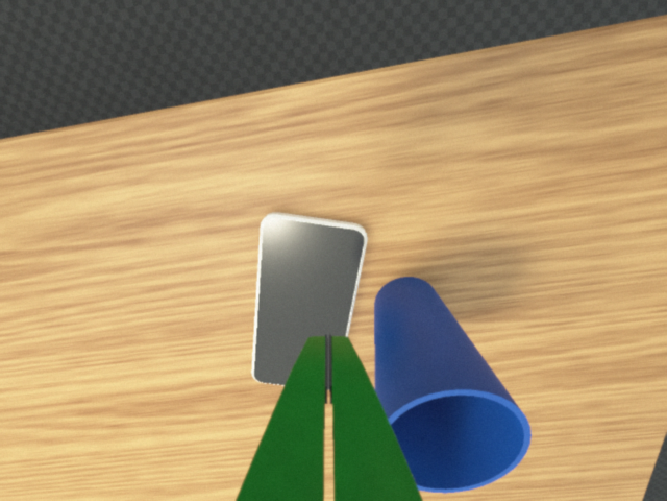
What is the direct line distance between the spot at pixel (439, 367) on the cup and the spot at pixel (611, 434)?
290 mm

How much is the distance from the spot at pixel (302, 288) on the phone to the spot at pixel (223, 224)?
71 mm

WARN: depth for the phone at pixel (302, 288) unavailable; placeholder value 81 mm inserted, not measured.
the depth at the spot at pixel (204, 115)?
201 mm

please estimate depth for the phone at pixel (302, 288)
240 mm

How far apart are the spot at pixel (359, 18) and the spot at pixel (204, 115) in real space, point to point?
771 mm

